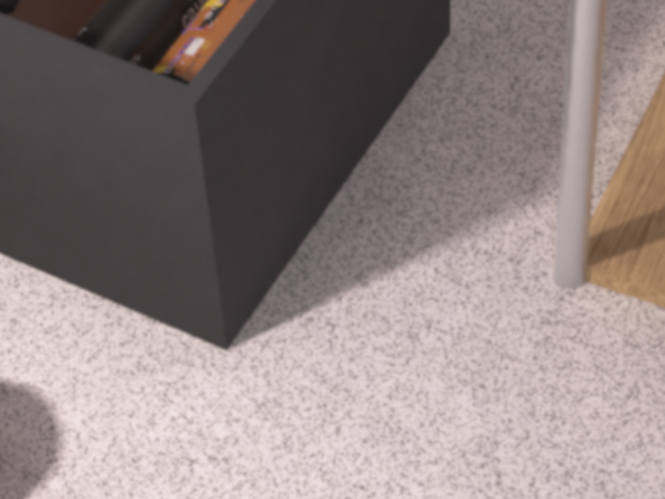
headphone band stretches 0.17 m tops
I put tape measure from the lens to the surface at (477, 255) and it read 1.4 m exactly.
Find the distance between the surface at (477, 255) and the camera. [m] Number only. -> 1.4
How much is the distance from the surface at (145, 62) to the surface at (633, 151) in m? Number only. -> 0.33
